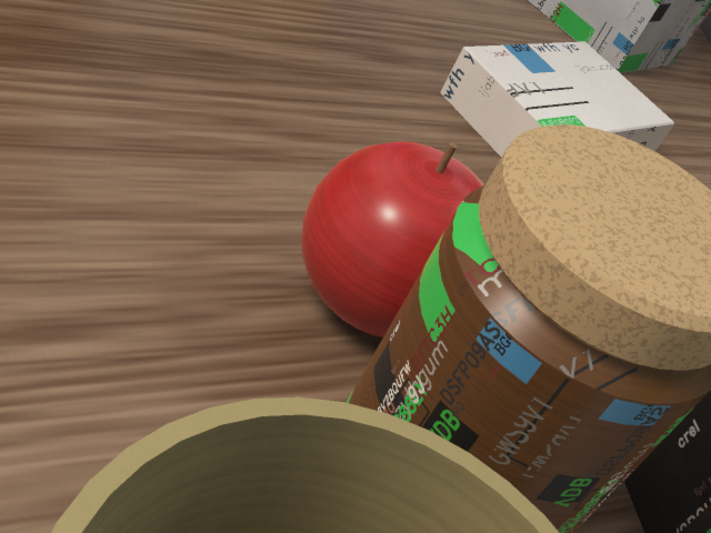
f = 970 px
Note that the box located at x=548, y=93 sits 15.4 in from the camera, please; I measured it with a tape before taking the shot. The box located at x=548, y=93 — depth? 15.4 in
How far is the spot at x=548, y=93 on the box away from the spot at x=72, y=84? 7.3 in
